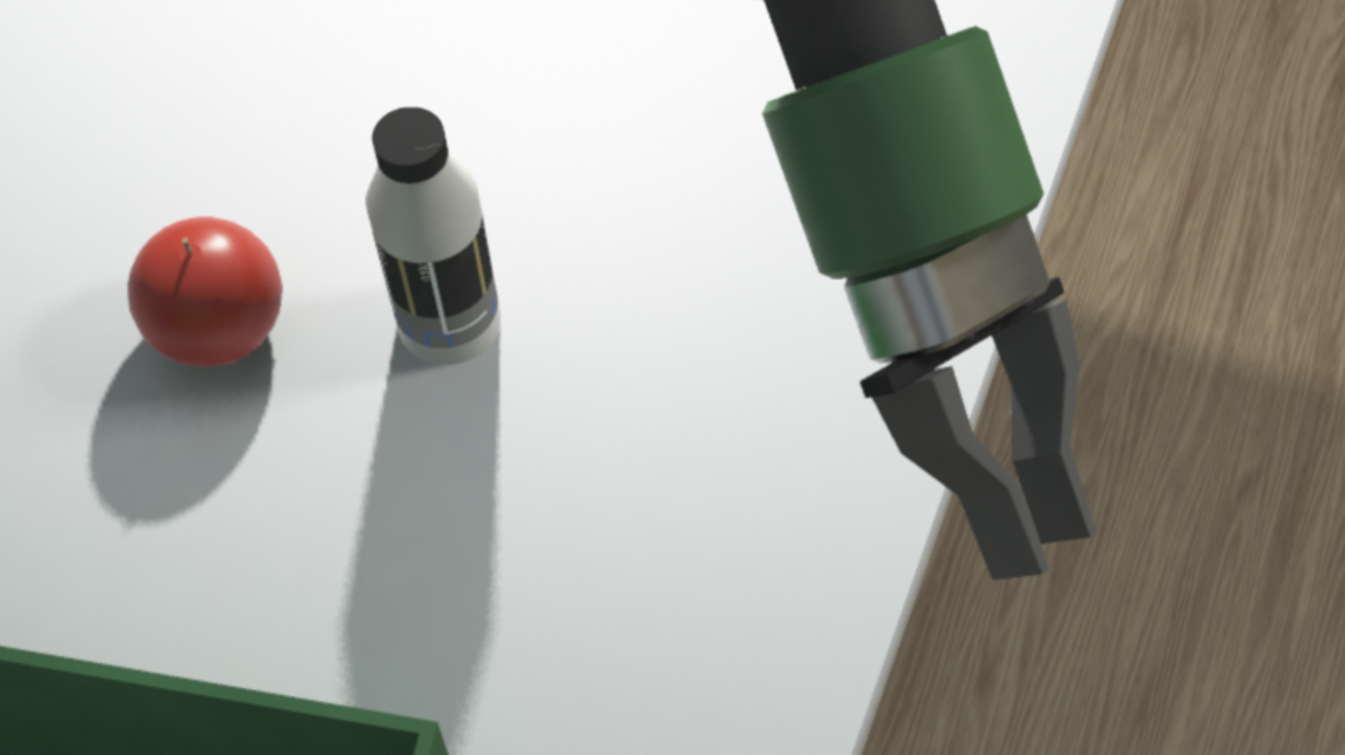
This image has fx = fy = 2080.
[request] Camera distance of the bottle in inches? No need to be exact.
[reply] Approx. 34 inches
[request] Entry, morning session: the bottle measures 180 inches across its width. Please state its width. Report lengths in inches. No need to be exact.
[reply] That 180 inches doesn't fit this picture. I'd estimate 2 inches.
